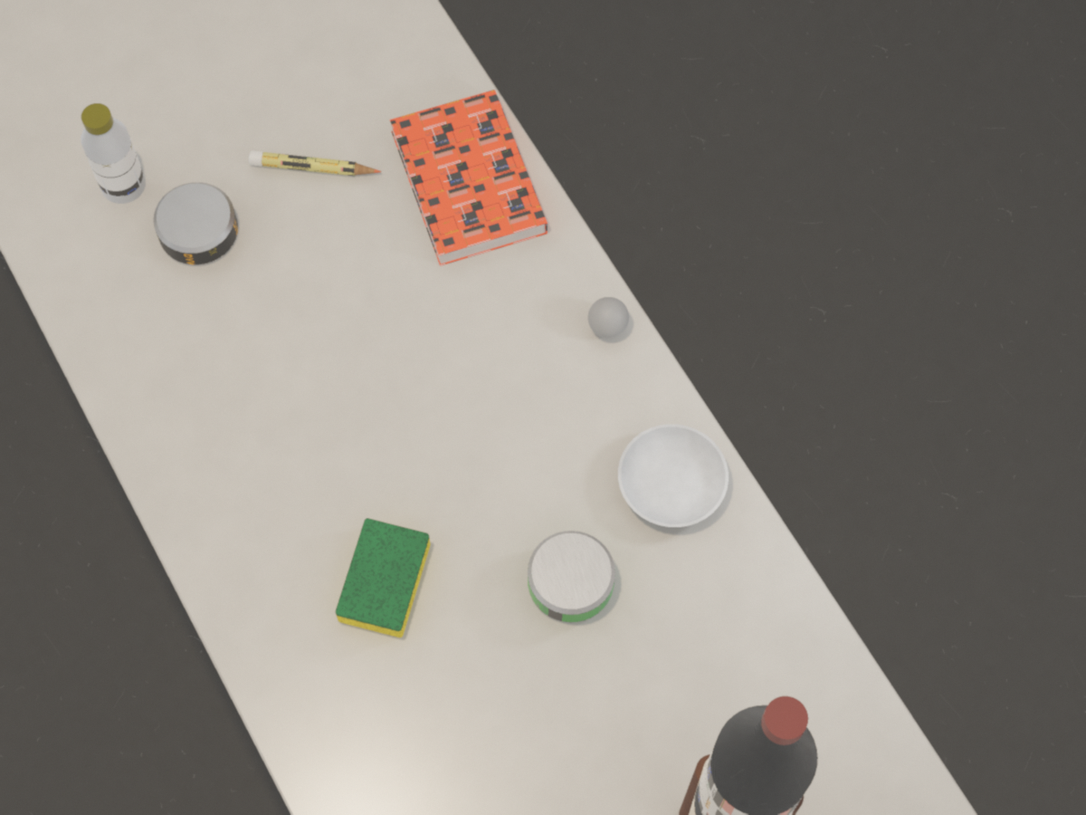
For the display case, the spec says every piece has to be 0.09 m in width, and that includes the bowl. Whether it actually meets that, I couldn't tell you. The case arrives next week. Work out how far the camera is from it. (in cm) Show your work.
Real size ~ 10.9 cm
Opposite edges: (618, 475), (728, 475)
Apparent size = 728 - 618 = 110 px
Focal length ~ 1830 px
Depth = focal length * real size / apparent size = 1830 * 10.9 / 110 = 181.3 cm
